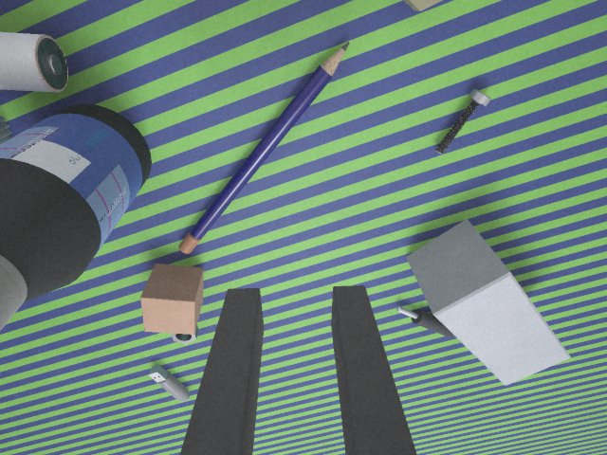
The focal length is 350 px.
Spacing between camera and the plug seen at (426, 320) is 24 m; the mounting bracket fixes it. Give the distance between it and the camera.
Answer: About 24.5 centimetres, going by the photo. Is 24 m a typo?
